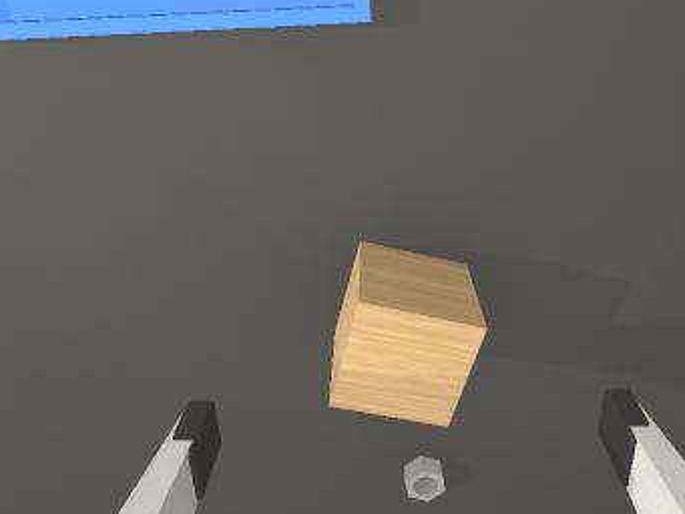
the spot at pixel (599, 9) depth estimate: 17 cm
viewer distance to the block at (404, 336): 18 cm
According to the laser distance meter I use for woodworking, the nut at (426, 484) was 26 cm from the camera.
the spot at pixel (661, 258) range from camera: 21 cm
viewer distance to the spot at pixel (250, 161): 20 cm
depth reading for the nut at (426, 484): 26 cm
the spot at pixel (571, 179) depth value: 19 cm
